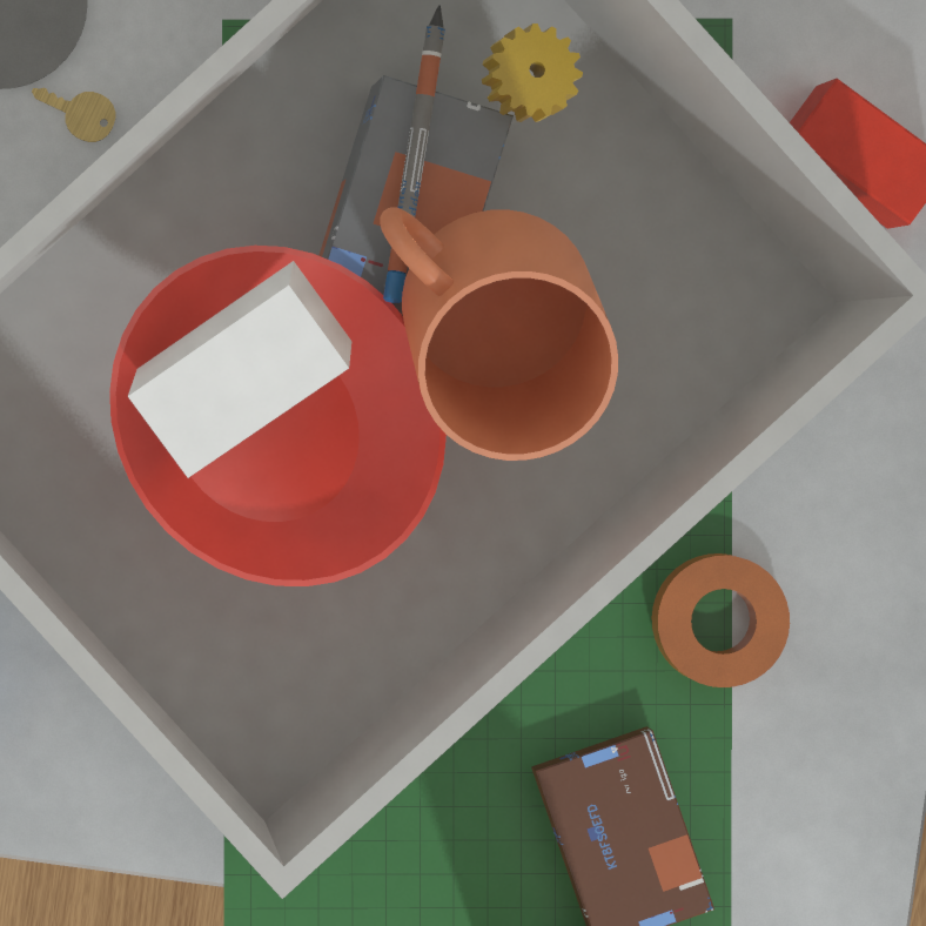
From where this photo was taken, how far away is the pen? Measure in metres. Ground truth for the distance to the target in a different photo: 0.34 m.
1.74

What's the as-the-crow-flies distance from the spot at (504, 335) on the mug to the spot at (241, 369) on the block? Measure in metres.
0.15

